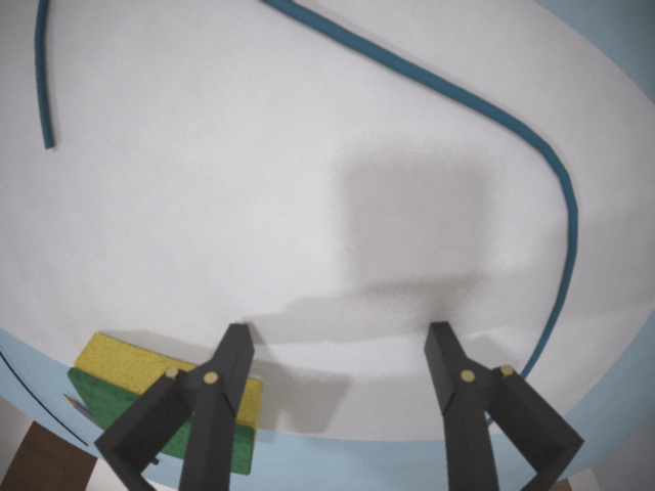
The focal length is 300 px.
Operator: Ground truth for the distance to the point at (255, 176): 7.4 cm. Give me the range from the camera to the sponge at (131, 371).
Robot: 9.5 cm
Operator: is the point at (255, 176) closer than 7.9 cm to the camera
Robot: yes
